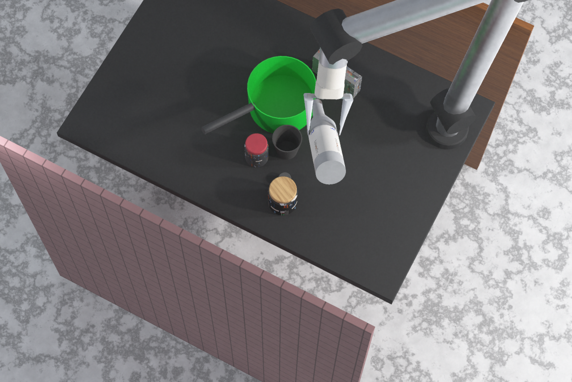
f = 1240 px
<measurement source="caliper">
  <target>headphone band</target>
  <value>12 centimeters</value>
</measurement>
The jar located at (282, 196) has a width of 8 centimeters.
